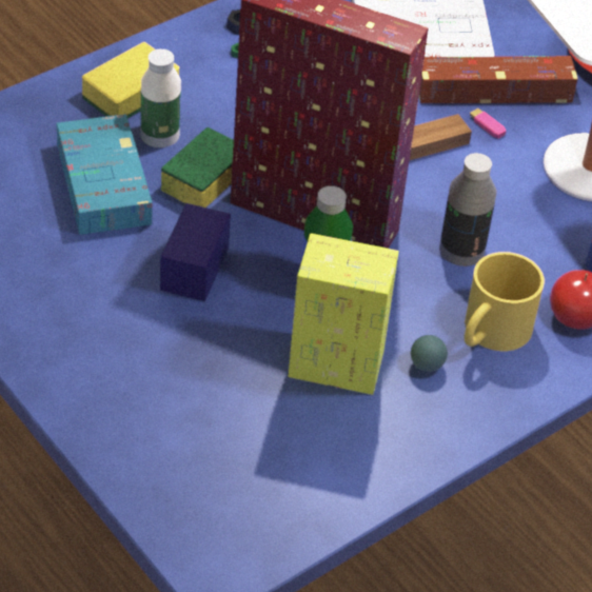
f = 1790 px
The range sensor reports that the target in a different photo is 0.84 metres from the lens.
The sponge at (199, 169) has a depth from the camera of 2.09 metres.
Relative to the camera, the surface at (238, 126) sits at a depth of 2.01 metres.
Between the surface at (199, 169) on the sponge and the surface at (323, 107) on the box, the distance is 0.21 metres.
